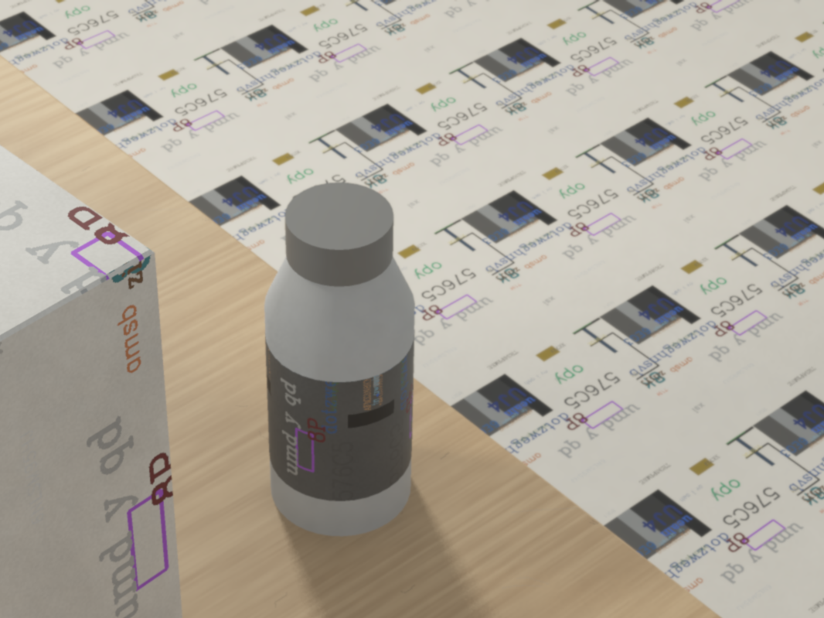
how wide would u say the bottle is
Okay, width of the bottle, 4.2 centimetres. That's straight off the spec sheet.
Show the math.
True size ≈ 4.2 cm (from the question)
So the width is 4.2 cm.
